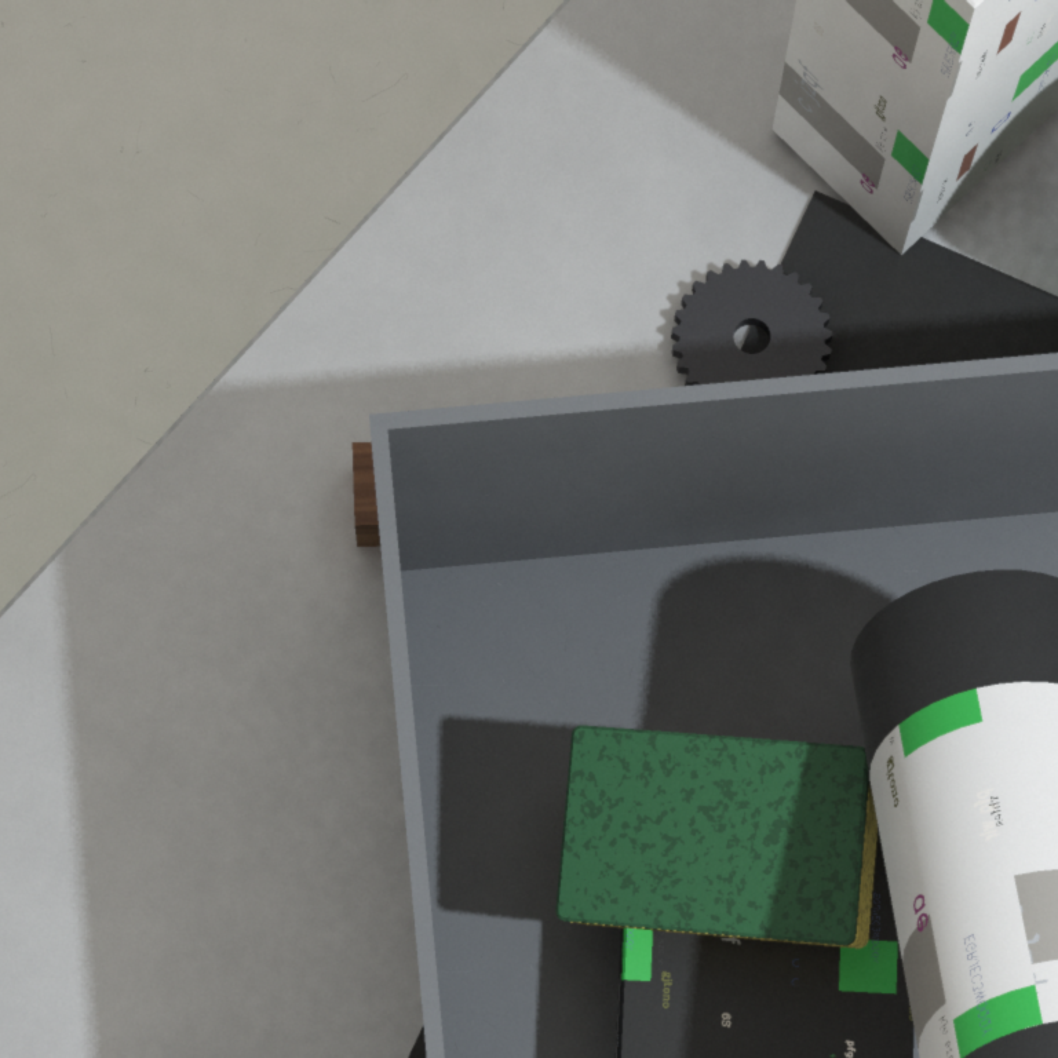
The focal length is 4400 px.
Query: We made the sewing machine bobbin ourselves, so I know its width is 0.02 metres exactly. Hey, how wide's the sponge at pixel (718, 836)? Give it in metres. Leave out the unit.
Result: 0.06
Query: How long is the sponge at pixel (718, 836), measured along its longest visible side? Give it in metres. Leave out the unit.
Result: 0.09
